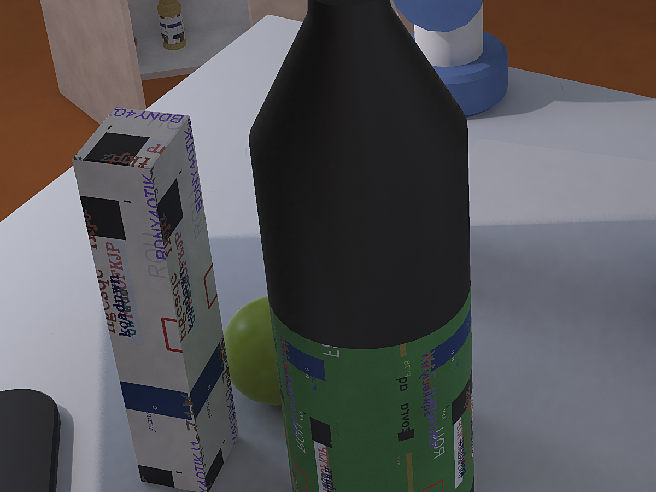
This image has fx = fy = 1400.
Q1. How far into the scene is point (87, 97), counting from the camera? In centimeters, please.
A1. Depth: 274.6 centimetres.

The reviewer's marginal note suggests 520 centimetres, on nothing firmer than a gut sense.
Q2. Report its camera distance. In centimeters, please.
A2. It's 274.6 centimetres away.

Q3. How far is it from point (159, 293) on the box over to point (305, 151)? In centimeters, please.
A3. It's about 15.1 centimetres.

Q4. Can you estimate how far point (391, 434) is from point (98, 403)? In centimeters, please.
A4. 24.6 centimetres or so.

